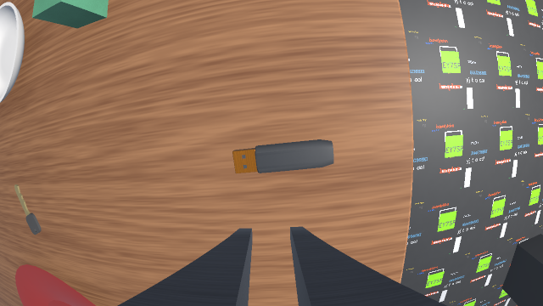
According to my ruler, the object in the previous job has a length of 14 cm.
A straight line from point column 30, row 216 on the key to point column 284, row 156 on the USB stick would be 24.9 cm long.
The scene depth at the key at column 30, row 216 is 16.4 cm.
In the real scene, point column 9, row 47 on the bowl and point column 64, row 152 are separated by 12.8 cm, point to point.
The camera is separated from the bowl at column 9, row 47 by 13.1 cm.
